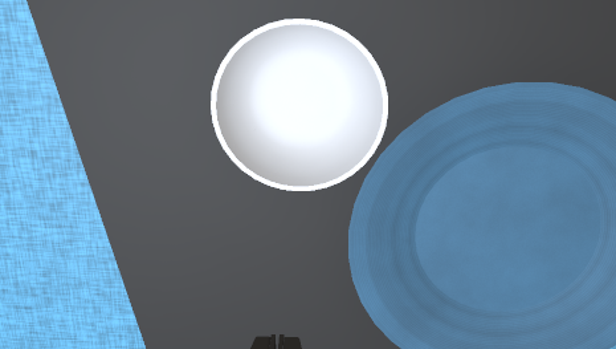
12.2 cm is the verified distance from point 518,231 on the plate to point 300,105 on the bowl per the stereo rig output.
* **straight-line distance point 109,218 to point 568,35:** 23.2 cm.
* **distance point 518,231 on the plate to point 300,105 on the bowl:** 12.2 cm.
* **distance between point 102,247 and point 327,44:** 15.5 cm.
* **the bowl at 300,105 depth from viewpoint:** 28.3 cm.
